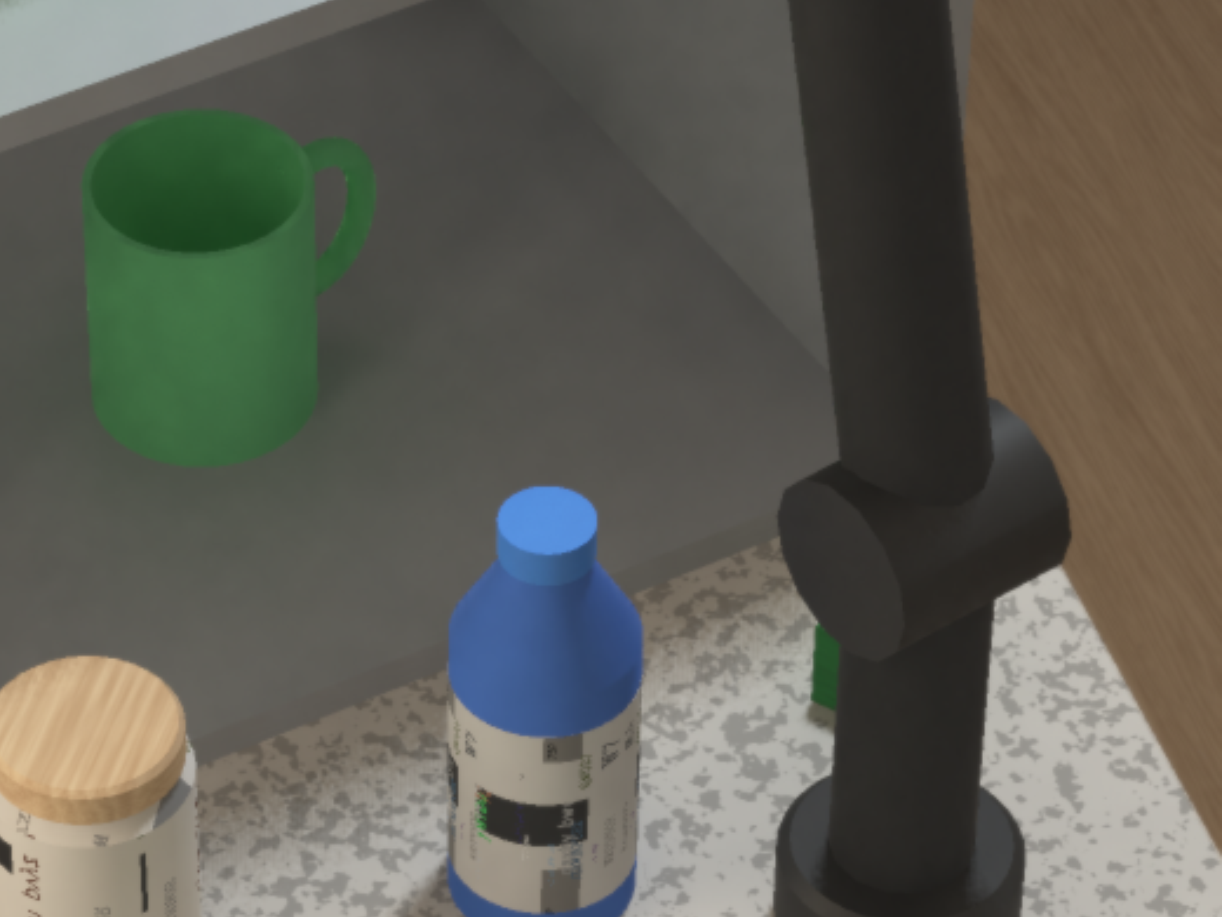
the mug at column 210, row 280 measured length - 0.12m
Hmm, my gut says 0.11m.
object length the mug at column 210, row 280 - 0.12m
